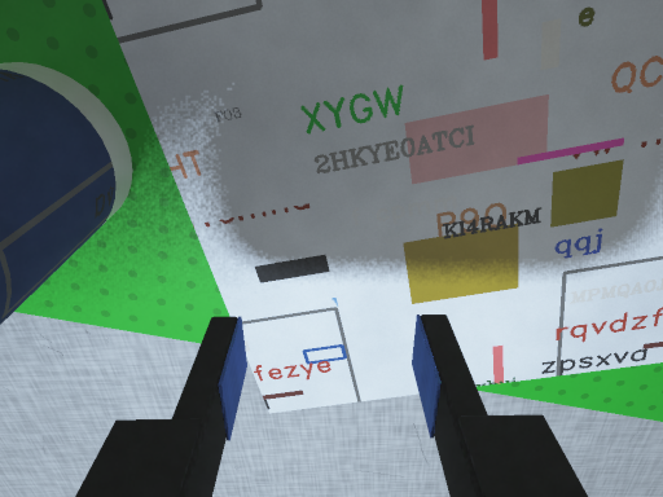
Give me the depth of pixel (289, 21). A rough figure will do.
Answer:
Roughly 15 cm.
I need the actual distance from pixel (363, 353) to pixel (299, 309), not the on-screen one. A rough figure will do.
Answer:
Roughly 4 cm.
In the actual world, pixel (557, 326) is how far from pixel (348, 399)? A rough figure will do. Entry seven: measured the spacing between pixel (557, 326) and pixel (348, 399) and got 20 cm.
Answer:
20 cm.
